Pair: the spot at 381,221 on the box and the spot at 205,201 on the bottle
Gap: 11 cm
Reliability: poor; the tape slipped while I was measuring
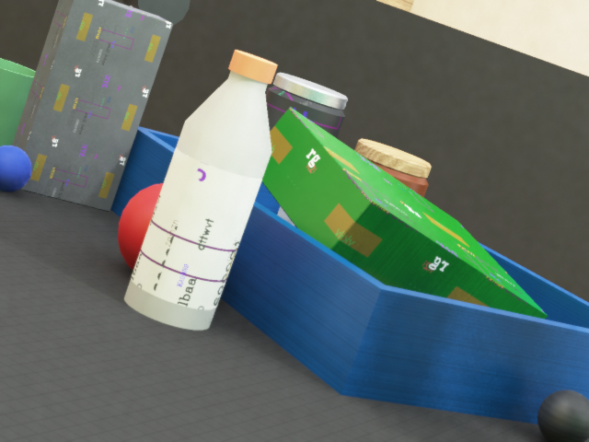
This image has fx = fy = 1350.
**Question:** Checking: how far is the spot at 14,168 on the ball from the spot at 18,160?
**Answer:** ~0.8 cm

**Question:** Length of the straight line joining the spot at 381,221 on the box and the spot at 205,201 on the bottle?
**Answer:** ~15.6 cm

